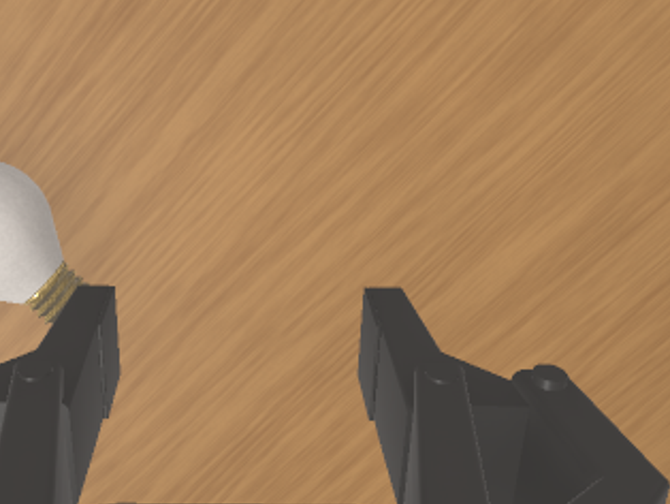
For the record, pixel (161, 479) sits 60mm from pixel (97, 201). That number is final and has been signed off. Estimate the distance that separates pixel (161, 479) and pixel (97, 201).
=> 60mm
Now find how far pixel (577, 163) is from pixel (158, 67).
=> 73mm
